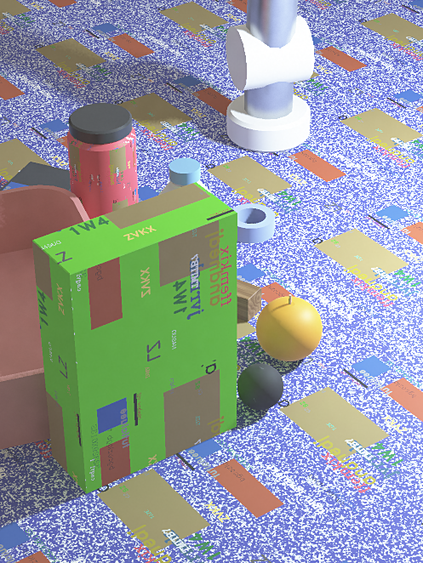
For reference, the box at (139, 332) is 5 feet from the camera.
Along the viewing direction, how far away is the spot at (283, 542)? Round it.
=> 5 feet.
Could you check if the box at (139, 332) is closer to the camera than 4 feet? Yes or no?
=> No.
